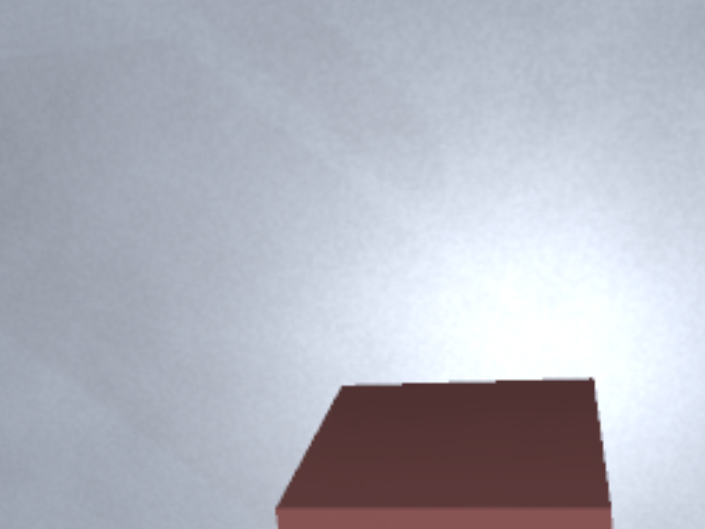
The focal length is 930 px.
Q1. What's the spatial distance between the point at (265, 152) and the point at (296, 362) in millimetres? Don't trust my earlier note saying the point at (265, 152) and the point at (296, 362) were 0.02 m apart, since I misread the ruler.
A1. 27

